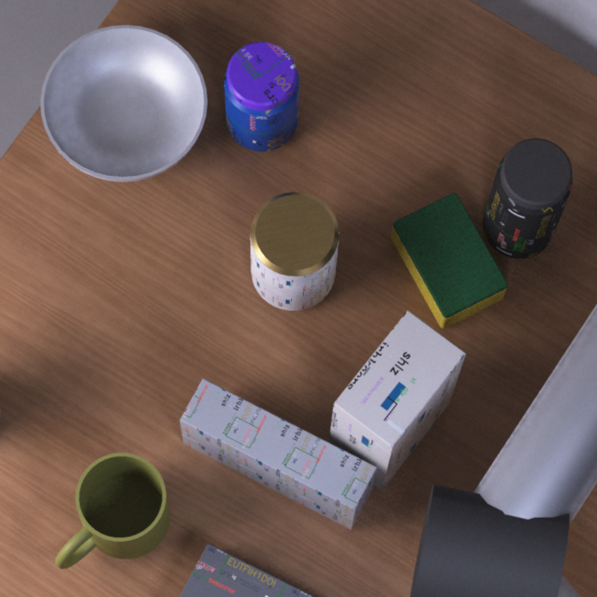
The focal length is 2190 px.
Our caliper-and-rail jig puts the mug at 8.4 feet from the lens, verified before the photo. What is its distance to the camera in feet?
The scene depth at the mug is 8.4 feet.

